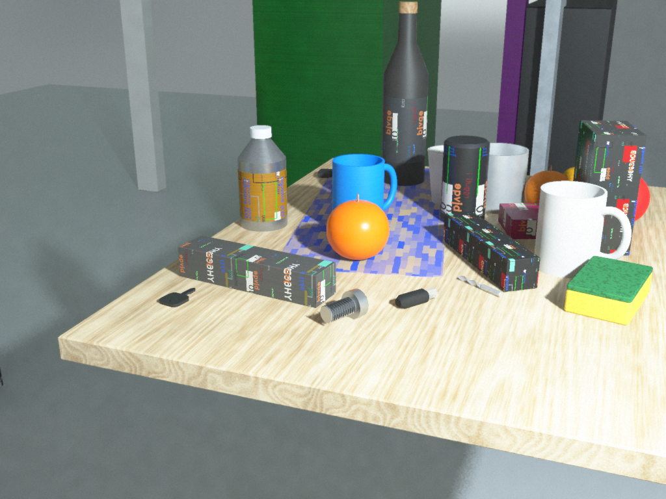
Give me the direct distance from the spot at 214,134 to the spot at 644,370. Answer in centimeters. 433.5 cm.
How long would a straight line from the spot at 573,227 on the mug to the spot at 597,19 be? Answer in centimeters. 152.7 cm.
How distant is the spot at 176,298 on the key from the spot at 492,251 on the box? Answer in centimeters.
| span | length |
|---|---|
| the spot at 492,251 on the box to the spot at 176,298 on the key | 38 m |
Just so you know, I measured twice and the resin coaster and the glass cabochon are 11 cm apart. I think there's been a mix-up: it looks like 37.7 cm, not 38 m.
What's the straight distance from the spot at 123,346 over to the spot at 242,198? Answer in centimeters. 37.4 cm.
